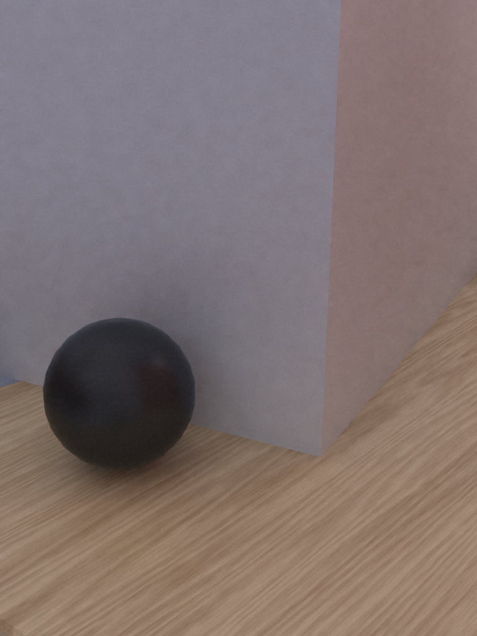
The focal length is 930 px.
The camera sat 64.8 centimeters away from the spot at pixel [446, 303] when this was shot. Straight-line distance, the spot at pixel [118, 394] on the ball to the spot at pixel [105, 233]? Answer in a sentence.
Measured in 3D, the distance from the spot at pixel [118, 394] on the ball to the spot at pixel [105, 233] is 10.2 centimeters.
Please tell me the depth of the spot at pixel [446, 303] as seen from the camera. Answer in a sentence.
Seen from the camera, the spot at pixel [446, 303] lies at a depth of 64.8 centimeters.
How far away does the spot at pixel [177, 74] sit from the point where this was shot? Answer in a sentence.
The distance between the lens and the spot at pixel [177, 74] is 42.5 centimeters.
